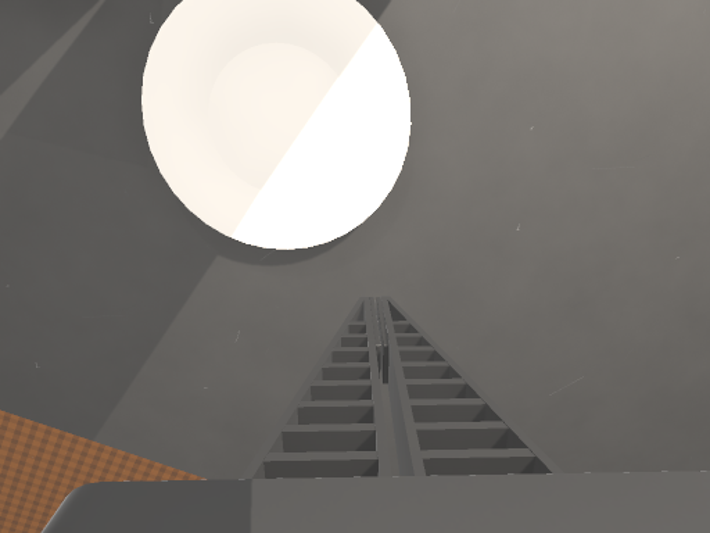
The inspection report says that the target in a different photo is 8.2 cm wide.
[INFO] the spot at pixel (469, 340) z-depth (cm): 37.4
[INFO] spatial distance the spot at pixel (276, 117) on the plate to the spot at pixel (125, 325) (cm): 21.1
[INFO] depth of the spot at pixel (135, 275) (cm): 33.6
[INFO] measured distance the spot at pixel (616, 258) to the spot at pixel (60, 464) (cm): 164.9
